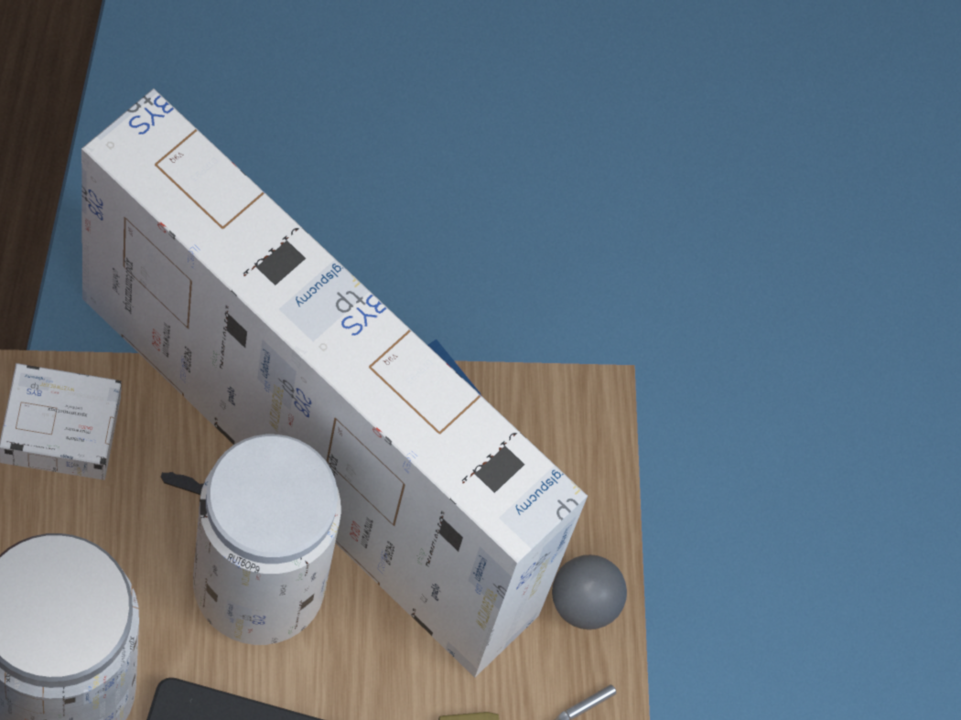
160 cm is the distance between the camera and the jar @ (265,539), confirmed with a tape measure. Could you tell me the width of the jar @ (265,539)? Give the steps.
Distance ≈ 160.0 cm, as given
Edges: (198, 528), (332, 550)
Size in pixels = √((332 - 198)² + (550 - 528)²) = 136 px
Focal length ≈ 3220 px
Physical size = distance × size in pixels / focal length = 160.0 × 136 / 3220 = 6.8 cm
